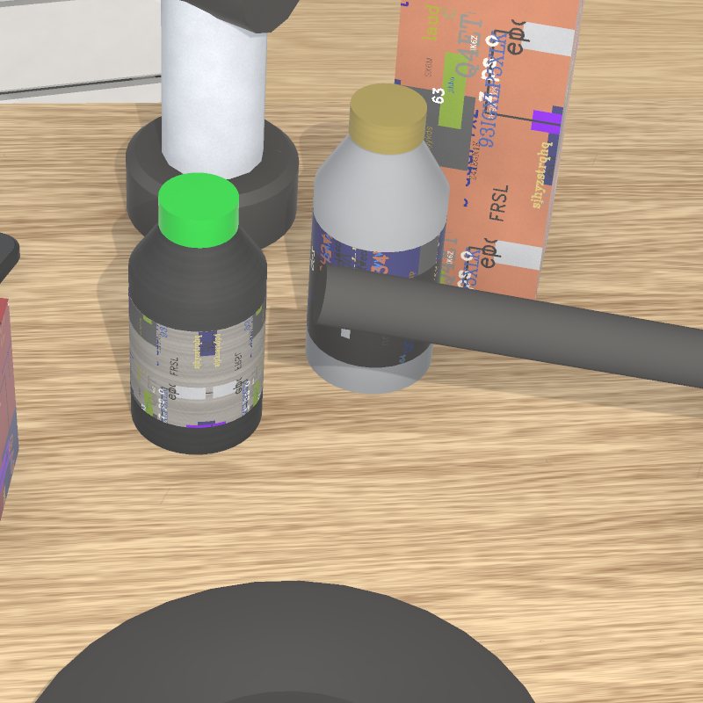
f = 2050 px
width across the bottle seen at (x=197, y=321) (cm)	5.2
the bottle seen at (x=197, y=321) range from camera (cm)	77.7
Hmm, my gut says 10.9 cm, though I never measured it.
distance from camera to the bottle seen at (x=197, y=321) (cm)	77.7
